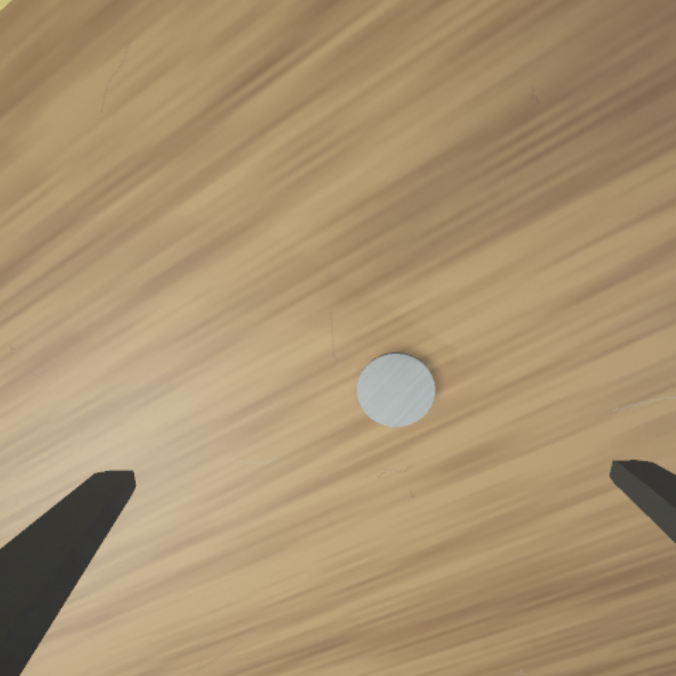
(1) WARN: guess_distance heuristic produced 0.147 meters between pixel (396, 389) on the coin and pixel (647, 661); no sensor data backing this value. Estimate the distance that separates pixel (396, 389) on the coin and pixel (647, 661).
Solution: 0.124 meters
